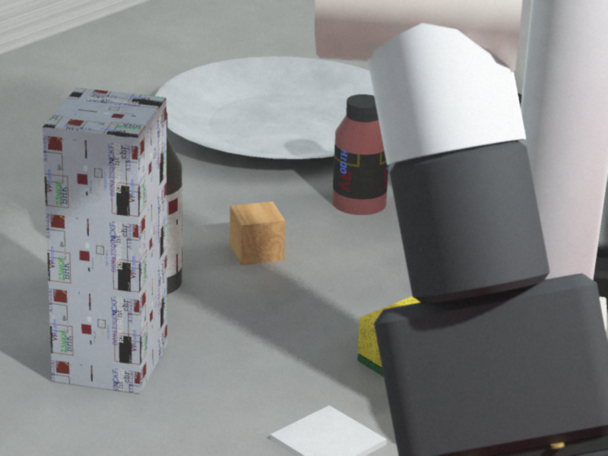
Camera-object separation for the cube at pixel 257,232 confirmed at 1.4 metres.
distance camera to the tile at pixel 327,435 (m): 1.186
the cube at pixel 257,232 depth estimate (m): 1.4
